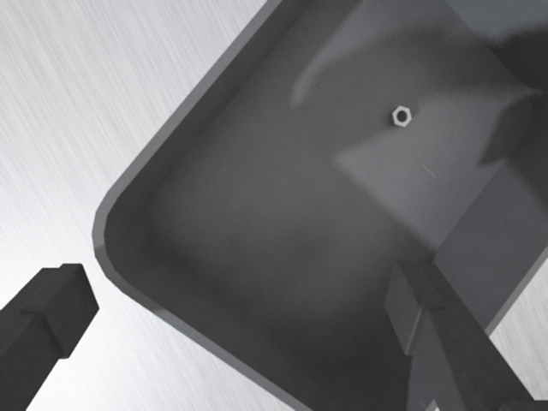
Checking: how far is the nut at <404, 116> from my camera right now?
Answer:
Roughly 16.1cm
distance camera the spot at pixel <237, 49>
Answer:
Roughly 9.9cm
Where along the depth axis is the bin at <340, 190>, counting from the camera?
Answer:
Roughly 16.1cm
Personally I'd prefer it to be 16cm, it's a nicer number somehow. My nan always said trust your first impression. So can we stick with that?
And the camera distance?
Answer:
Roughly 16.1cm
